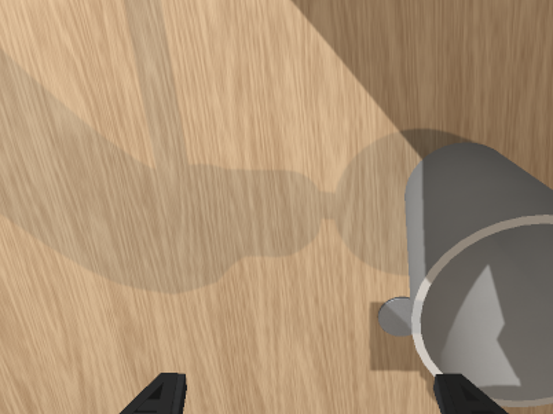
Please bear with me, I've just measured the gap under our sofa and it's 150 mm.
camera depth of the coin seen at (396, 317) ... 330 mm.
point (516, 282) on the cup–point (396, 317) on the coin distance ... 79 mm.
